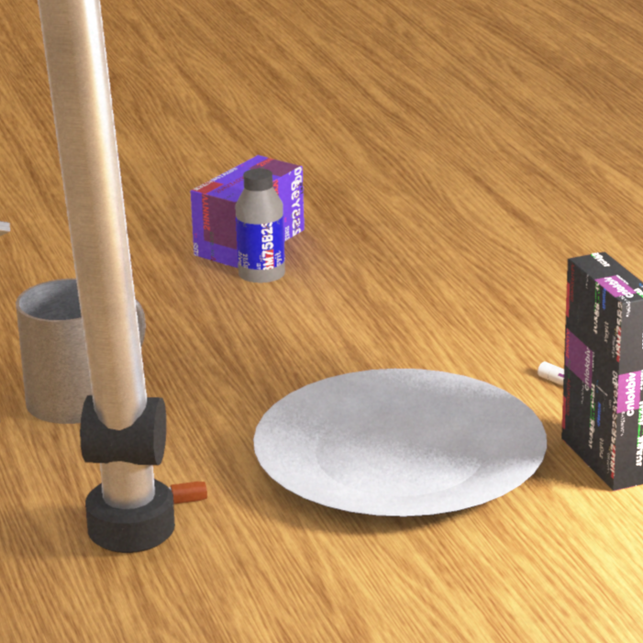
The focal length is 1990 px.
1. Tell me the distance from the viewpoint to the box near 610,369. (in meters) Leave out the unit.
1.63
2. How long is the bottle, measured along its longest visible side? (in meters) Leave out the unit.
0.12
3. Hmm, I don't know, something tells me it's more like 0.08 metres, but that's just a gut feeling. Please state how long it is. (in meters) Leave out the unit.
0.12
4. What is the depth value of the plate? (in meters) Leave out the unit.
1.75
